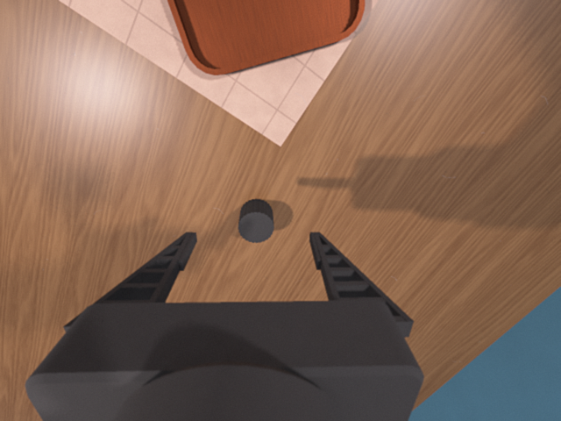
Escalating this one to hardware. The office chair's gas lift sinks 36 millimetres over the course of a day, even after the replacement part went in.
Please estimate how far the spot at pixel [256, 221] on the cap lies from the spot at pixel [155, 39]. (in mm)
175 millimetres
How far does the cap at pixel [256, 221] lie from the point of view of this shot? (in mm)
264 millimetres
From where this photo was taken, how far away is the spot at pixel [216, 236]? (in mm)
306 millimetres
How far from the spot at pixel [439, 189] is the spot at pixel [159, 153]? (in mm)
295 millimetres
